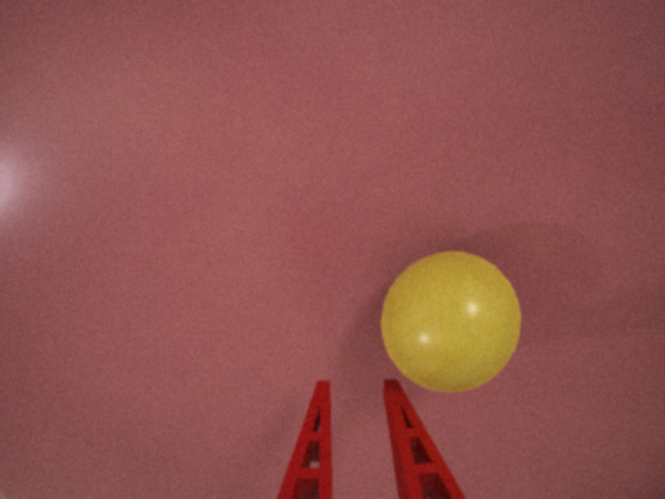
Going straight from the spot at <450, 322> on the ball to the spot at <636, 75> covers 0.115 metres.
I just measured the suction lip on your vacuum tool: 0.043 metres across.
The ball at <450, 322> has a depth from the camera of 0.101 metres.
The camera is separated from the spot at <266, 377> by 0.154 metres.
